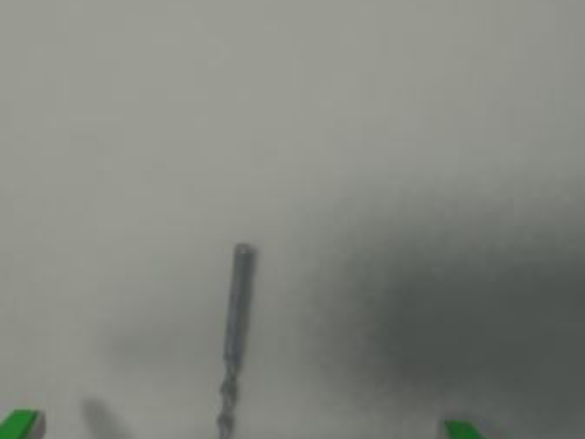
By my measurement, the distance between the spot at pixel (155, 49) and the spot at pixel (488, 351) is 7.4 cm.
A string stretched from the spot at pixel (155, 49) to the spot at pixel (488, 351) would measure 7.4 cm.
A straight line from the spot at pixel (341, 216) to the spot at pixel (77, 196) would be 4.4 cm long.
